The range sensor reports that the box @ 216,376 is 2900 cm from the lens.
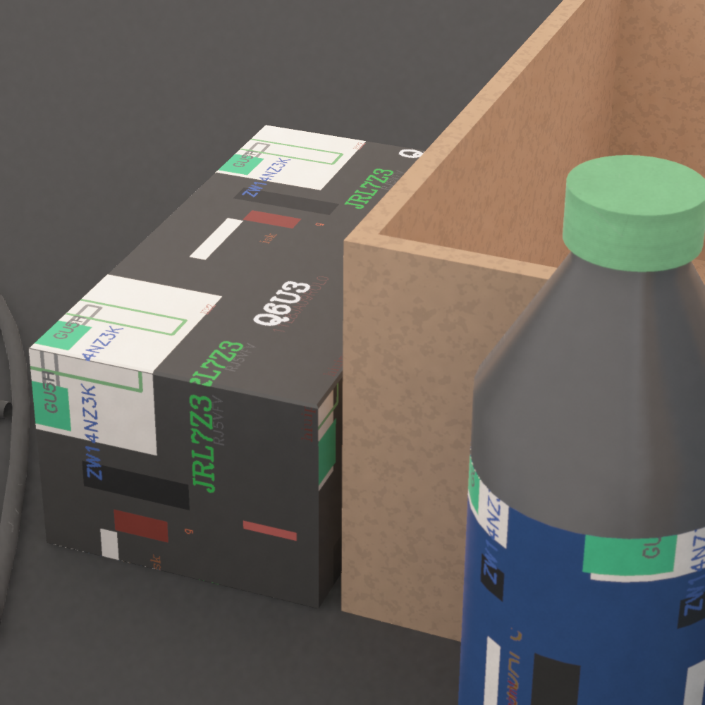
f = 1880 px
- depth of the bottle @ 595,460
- around 40 cm
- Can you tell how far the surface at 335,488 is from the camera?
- around 54 cm
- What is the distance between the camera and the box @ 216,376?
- Roughly 52 cm. The 2900 cm figure must have the wrong number or unit.
